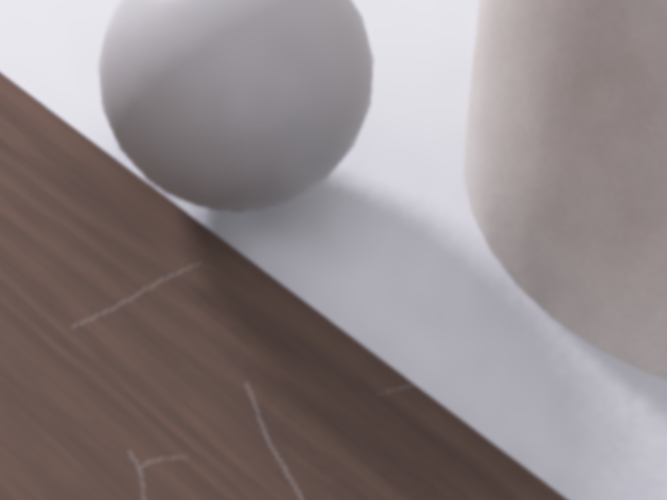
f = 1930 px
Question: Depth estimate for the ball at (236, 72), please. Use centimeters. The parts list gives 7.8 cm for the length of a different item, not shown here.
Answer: 25.9

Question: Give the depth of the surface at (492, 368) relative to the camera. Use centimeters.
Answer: 27.1

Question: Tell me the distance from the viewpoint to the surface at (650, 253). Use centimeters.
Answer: 25.6

